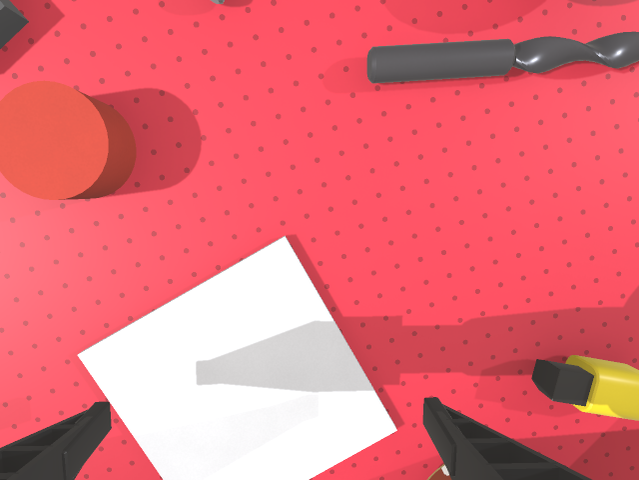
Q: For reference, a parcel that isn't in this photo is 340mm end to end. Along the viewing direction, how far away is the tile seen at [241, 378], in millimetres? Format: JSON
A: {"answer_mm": 164}
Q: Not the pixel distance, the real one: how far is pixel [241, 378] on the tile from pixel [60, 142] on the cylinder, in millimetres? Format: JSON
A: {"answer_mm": 111}
